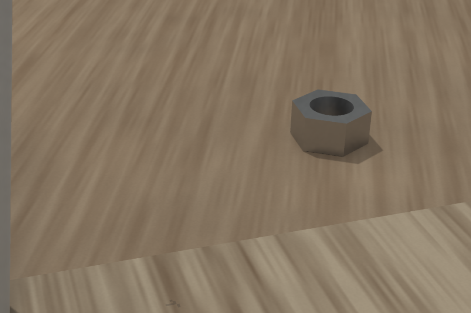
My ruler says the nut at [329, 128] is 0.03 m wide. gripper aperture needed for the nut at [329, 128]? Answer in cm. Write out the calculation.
True span ≈ 3.0 cm (your figure)
So the width is 3.0 cm.
